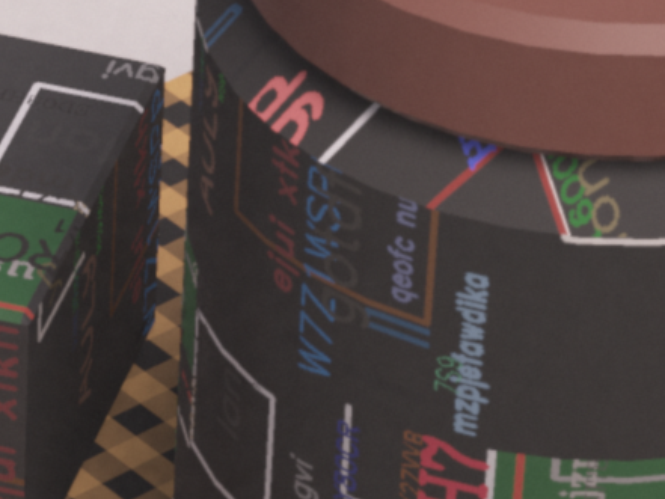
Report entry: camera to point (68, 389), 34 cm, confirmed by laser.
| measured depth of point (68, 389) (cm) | 34 |
